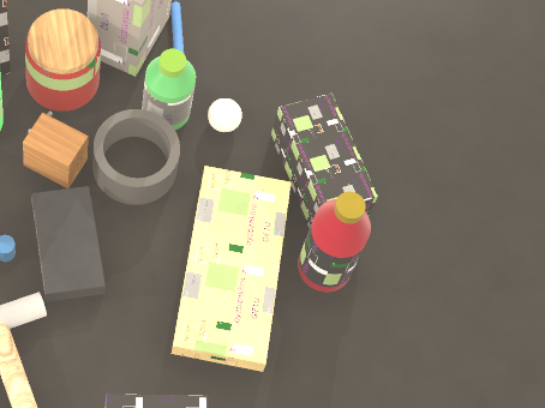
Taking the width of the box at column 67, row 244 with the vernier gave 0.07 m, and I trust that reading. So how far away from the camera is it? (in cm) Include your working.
Actual size = 7.0 cm (given)
Opposite edges: (39, 247), (97, 239)
Size in pixels = sqrt((97 - 39)^2 + (247 - 239)^2) = 59 px
Focal length: about 1430 px
Depth = focal length * actual size / size in pixels = 1430 * 7.0 / 59 = 169.7 cm
